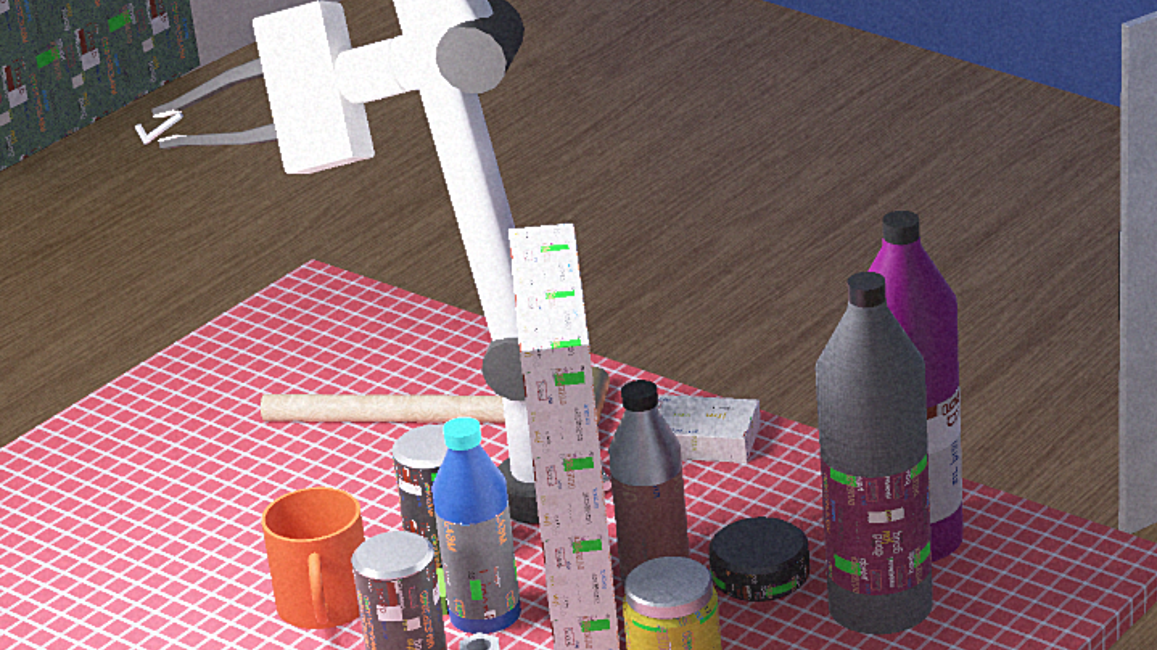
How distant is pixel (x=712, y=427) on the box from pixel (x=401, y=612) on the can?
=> 0.43 metres
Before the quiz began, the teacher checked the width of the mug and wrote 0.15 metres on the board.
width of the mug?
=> 0.15 metres
